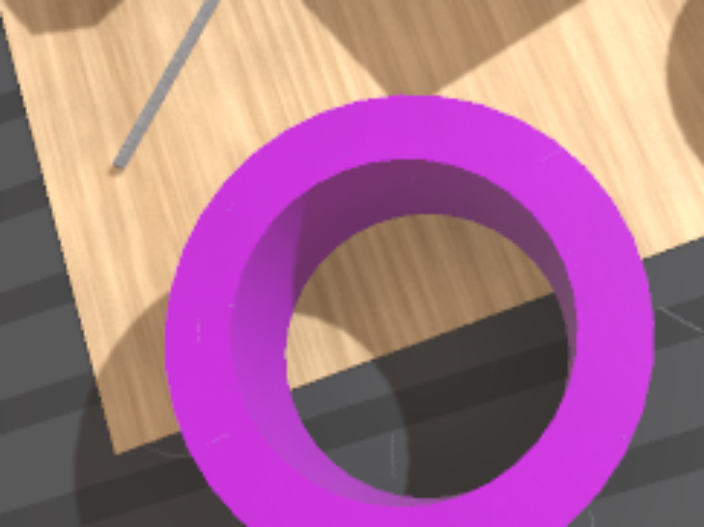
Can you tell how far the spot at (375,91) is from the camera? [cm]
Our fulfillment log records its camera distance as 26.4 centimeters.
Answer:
26.4 cm.
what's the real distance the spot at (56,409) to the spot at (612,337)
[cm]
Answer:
15.8 cm
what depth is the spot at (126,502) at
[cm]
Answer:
25.4 cm.
